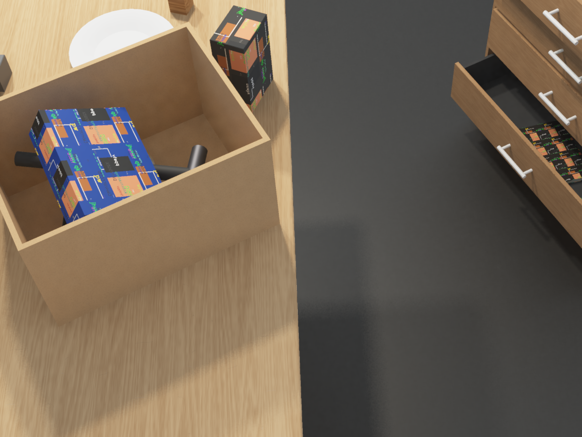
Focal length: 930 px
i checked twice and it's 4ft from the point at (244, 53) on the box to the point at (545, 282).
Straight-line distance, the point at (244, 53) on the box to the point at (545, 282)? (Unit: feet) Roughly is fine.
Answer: 4ft
